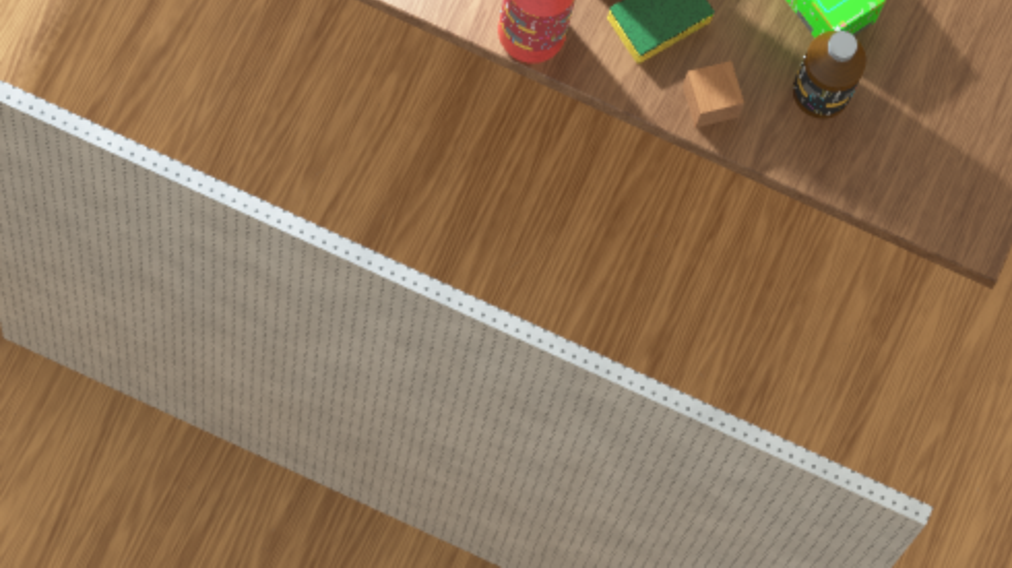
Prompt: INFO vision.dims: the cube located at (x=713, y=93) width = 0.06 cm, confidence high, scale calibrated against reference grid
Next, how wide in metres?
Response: That 0.06 cm doesn't fit this picture. I'd estimate 0.06 m.

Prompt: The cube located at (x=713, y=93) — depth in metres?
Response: about 4.26 m

